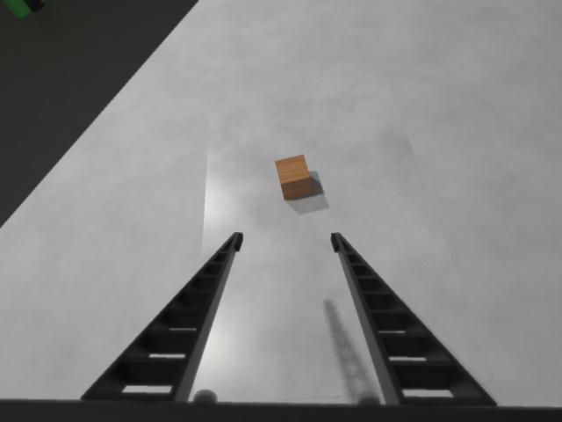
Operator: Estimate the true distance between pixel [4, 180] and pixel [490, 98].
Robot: About 2054mm
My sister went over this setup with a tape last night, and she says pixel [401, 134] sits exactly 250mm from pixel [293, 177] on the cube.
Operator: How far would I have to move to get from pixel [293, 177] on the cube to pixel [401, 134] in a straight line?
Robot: 250mm
